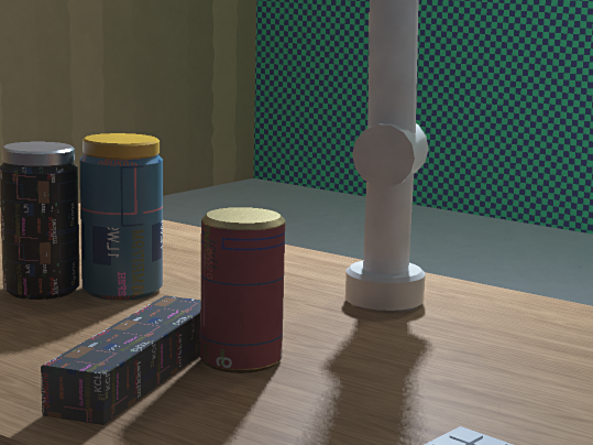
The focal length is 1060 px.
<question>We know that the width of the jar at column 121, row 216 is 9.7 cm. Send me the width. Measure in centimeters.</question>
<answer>9.7</answer>
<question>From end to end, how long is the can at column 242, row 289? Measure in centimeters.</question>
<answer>17</answer>
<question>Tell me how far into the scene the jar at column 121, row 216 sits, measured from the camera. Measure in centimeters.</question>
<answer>128.9</answer>
